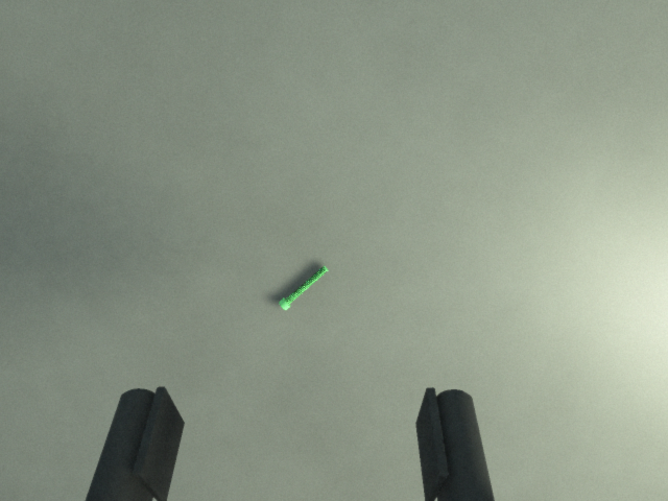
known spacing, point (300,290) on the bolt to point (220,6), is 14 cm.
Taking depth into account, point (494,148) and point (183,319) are 18.6 cm apart.
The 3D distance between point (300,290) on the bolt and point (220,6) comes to 14 cm.
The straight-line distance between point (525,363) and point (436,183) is 12.2 cm.
